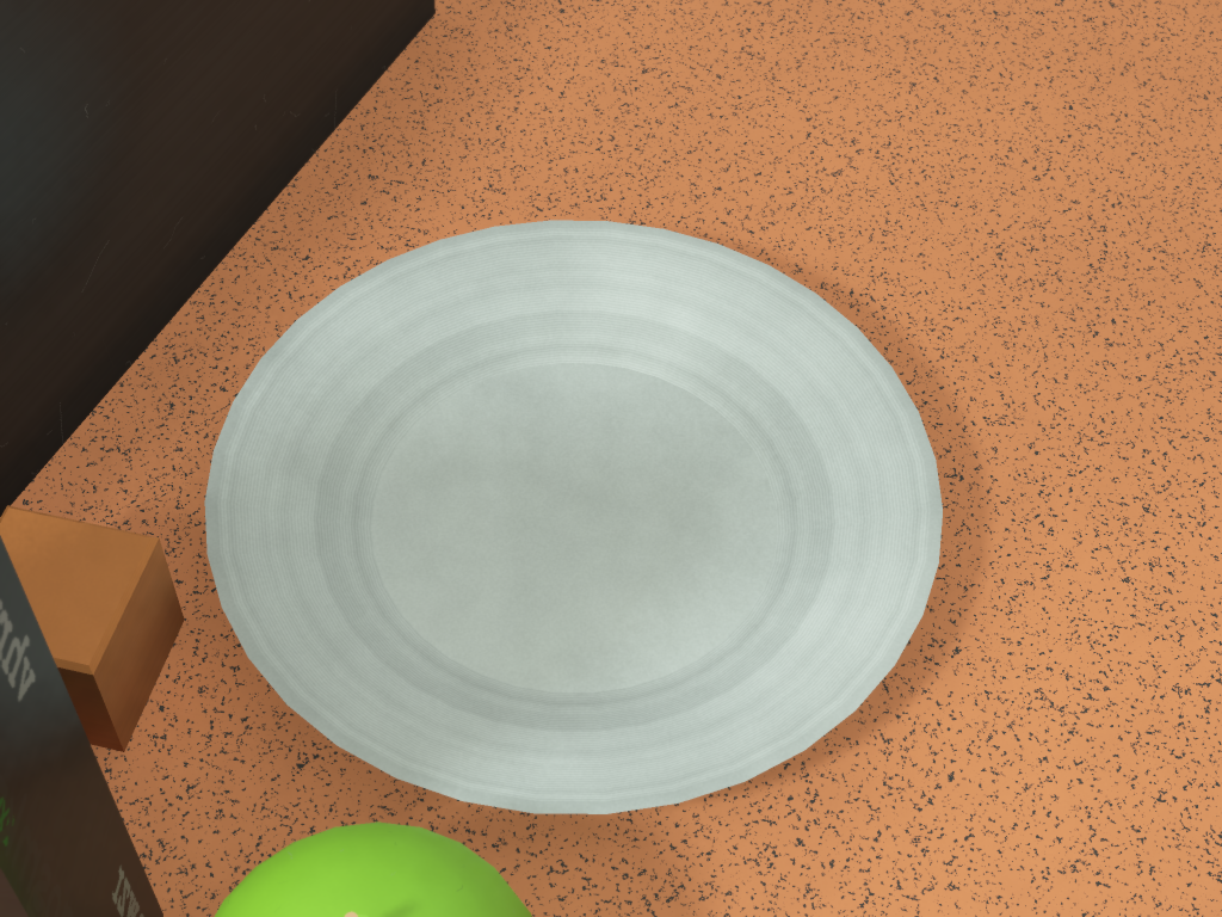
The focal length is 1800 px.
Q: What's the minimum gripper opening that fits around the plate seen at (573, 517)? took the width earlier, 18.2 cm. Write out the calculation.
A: Actual size = 18.2 cm (from the question)
So the width is 18.2 cm.
